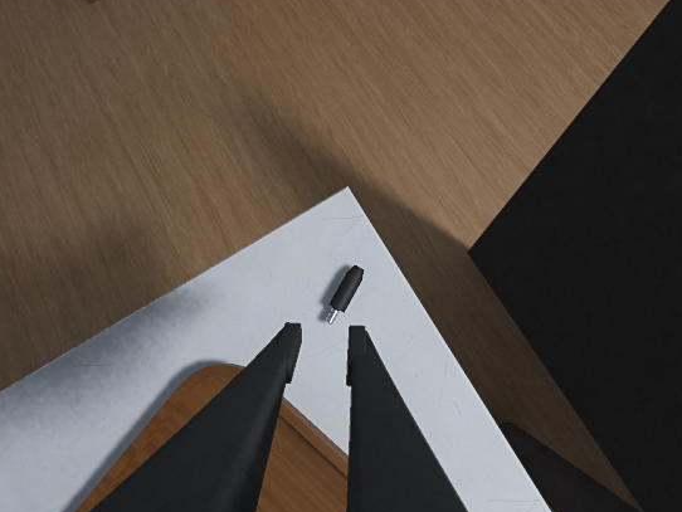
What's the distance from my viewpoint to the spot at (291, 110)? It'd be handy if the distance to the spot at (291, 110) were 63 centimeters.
138.4 centimeters
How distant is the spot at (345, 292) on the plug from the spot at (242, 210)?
114.4 centimeters
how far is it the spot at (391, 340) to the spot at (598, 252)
48.5 centimeters
